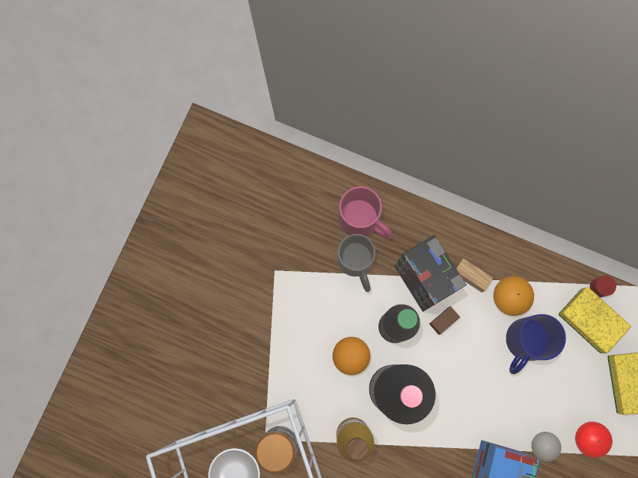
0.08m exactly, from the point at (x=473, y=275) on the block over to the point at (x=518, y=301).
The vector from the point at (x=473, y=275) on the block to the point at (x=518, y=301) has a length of 0.08m.
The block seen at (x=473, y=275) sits 1.16m from the camera.
